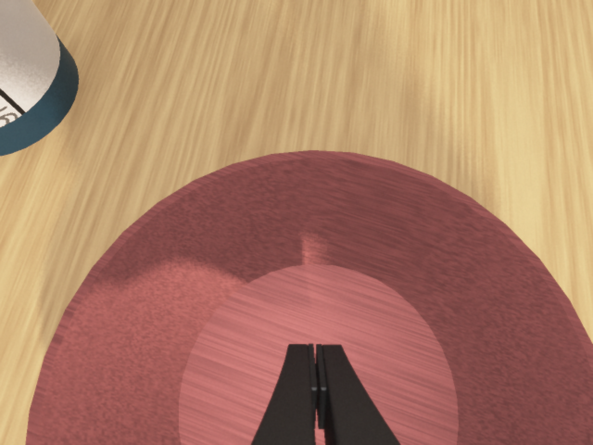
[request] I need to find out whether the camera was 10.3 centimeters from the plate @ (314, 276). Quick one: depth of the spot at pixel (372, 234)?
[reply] 13.9 centimeters
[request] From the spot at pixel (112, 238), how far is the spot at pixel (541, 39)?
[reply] 20.8 centimeters
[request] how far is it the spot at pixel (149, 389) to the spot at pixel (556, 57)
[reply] 21.6 centimeters
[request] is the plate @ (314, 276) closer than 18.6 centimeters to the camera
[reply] yes
